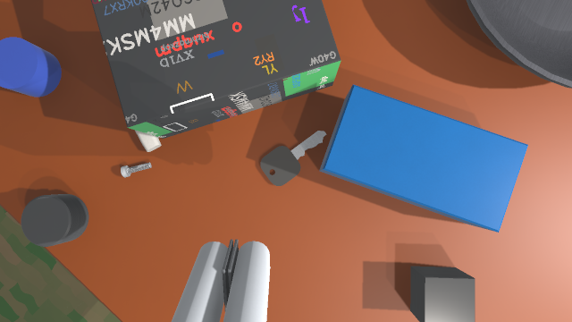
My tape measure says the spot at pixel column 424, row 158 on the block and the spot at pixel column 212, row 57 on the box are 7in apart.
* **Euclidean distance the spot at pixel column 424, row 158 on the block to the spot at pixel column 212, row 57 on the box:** 7in
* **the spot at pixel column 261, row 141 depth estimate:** 14in
